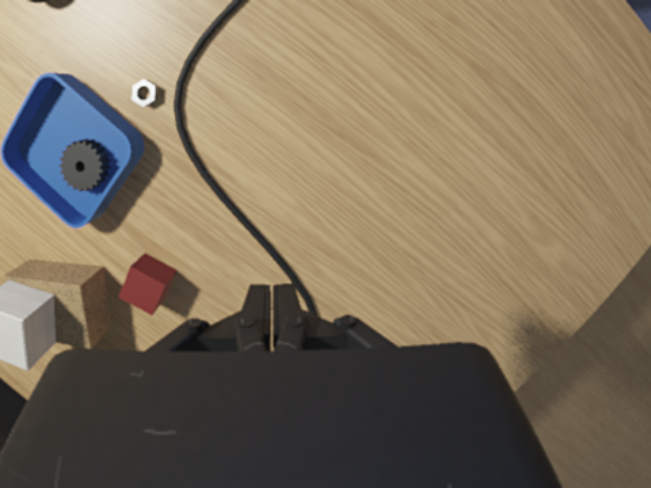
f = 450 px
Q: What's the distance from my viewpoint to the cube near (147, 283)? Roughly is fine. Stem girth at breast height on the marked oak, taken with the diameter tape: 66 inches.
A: 14 inches
